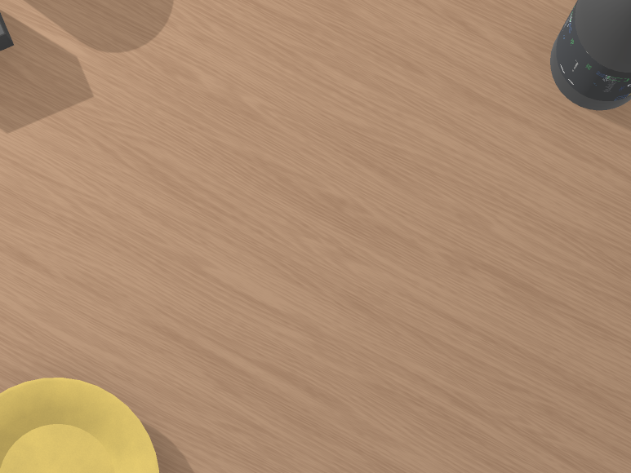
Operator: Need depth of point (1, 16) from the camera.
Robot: 1.5 metres.
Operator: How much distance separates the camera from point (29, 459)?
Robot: 1.47 metres.
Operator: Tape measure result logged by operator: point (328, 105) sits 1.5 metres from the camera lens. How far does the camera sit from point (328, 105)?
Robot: 1.5 metres.
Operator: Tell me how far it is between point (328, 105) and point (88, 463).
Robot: 0.33 metres.
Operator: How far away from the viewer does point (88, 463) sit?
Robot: 1.47 metres.
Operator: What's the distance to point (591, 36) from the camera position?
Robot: 1.32 metres.
